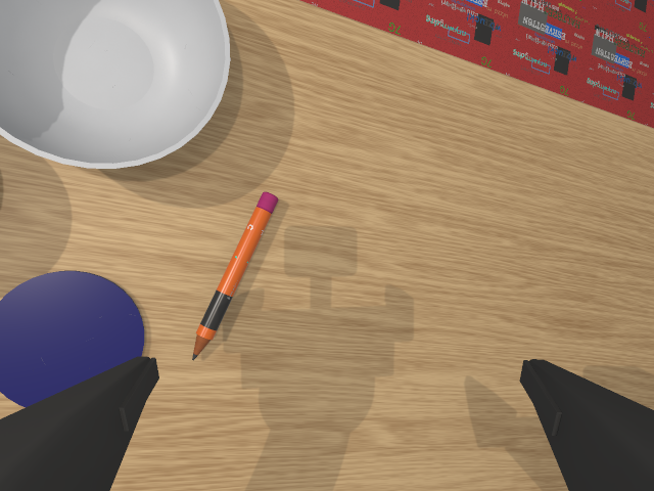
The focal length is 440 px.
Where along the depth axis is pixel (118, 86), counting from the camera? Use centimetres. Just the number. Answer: 28.3
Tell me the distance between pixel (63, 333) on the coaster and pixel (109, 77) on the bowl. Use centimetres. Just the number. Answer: 16.6
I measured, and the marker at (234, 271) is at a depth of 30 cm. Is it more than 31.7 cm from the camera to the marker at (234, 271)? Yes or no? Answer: No.
